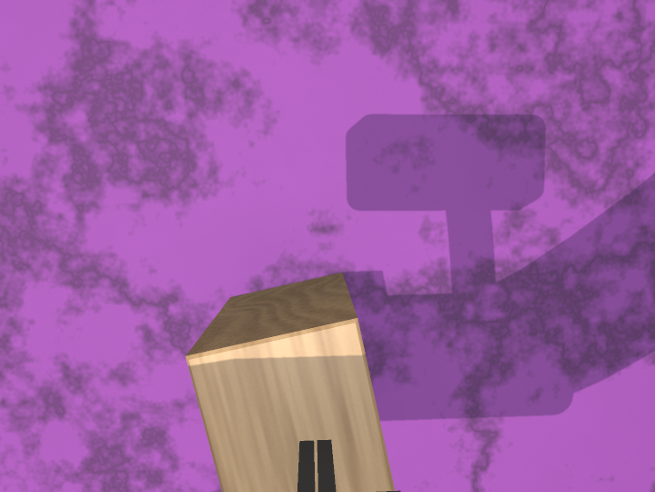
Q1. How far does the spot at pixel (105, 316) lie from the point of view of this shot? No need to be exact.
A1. 18 centimetres.

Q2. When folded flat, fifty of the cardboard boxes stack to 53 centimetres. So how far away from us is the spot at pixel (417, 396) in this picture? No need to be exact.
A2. 19 centimetres.

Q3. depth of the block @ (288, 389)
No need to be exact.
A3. 12 centimetres.

